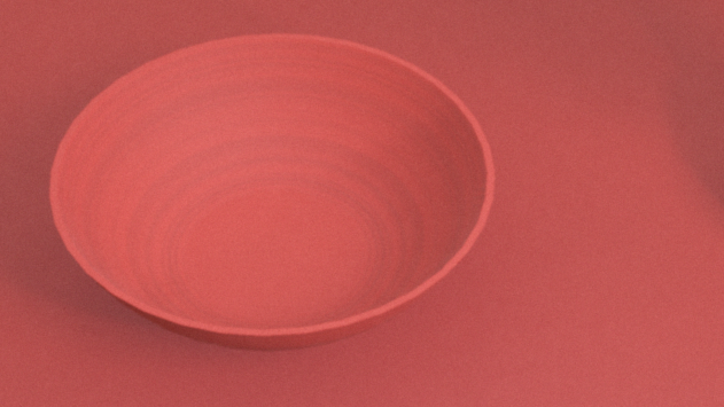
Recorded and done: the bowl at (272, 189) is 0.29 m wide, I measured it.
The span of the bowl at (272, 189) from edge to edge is 0.29 m.
